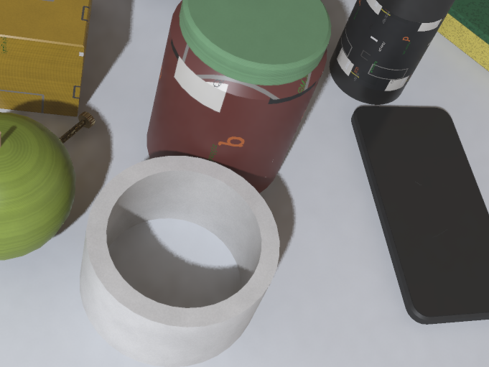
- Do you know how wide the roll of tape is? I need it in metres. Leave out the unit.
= 0.09
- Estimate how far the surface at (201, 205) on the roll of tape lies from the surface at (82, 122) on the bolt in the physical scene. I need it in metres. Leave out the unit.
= 0.09
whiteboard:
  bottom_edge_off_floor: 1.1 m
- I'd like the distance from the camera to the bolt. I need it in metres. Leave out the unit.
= 0.462
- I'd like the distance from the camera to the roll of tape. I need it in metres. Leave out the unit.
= 0.433
